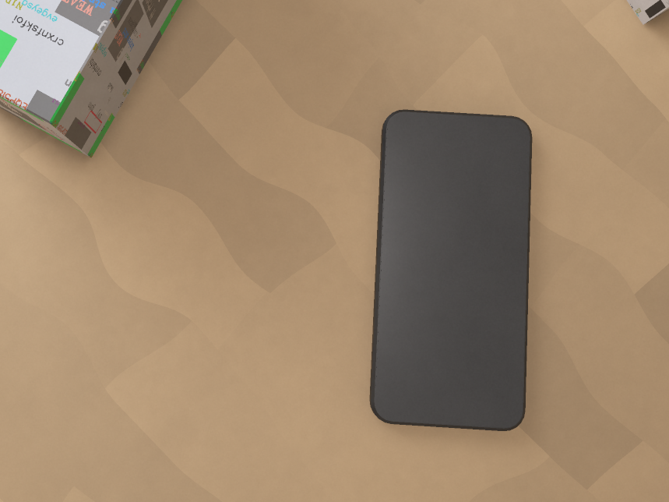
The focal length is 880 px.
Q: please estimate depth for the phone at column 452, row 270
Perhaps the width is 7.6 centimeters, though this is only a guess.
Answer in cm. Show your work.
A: Real span ≈ 7.8 cm
Edge pixels: (375, 266), (528, 273)
Span in pixels = √((528 - 375)² + (273 - 266)²) = 153 px
Distance from the camera = focal length · real span / span in pixels = 880 · 7.8 / 153 = 44.9 cm
